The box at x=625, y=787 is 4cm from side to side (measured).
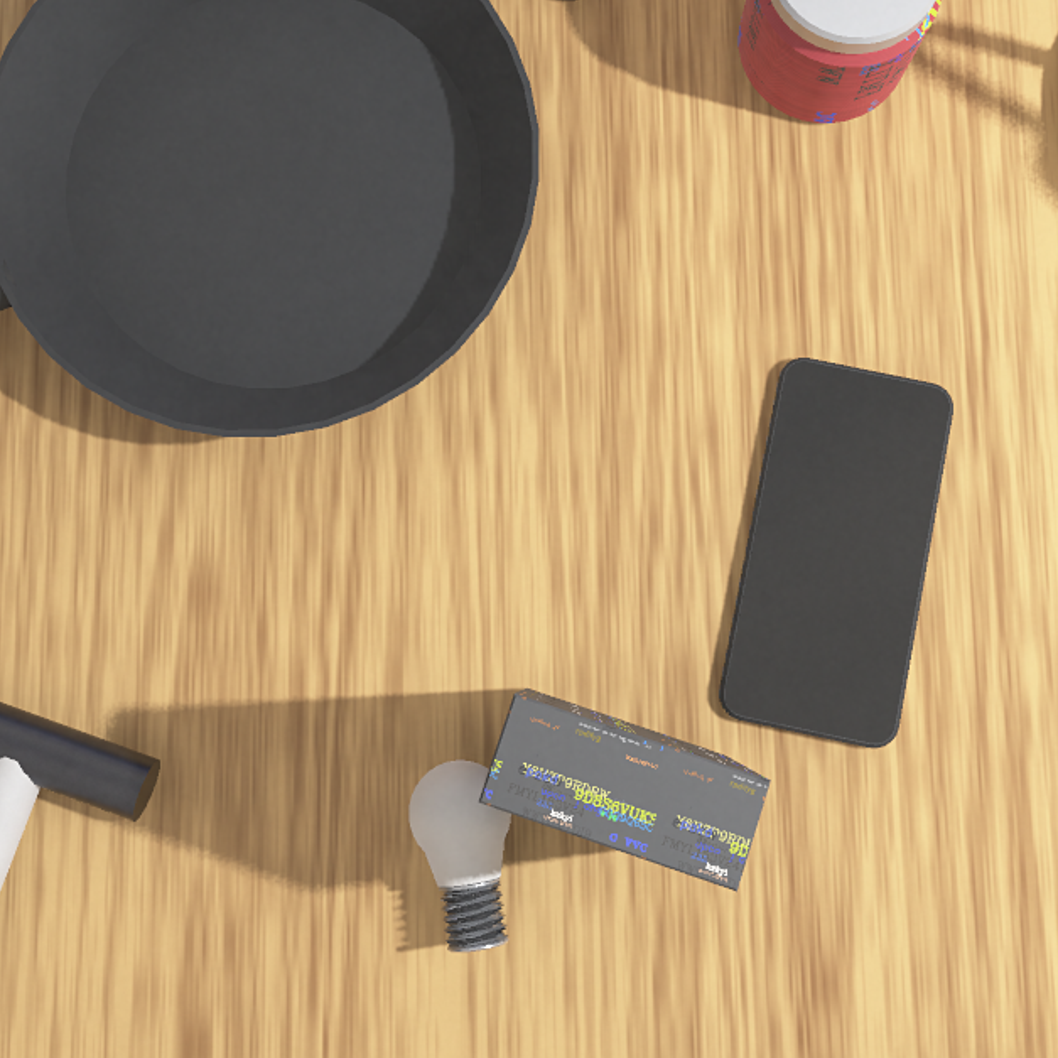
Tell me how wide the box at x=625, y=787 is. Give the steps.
True size = 4.0 cm (as stated)
Answer: 4.0 cm
